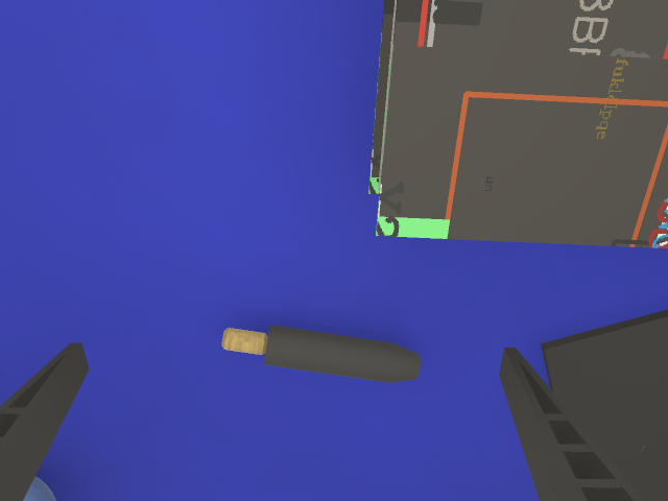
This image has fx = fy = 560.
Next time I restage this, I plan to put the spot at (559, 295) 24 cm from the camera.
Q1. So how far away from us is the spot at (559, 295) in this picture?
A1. 14 cm

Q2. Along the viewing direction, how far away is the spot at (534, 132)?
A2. 9.7 cm

